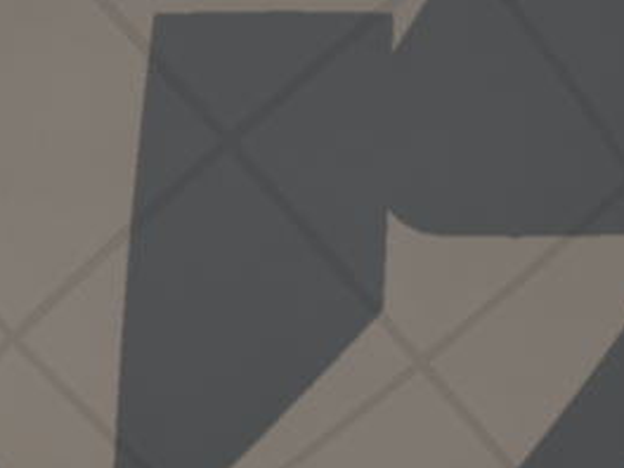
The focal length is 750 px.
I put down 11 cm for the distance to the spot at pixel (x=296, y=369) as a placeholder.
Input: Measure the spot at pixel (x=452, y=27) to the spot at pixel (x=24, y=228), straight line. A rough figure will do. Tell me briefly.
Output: About 8 cm, straight-line.
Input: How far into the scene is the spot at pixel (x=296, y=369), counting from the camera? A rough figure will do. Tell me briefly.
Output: Approximately 13 cm.
